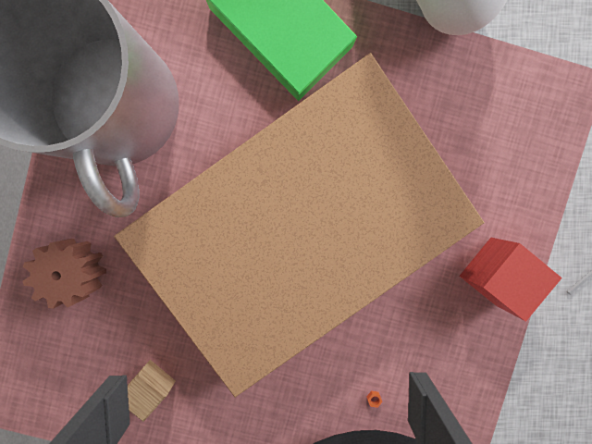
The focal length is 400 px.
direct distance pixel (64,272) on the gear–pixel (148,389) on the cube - 4 inches
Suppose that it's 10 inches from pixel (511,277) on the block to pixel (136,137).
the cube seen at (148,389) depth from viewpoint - 11 inches
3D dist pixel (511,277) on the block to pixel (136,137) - 10 inches
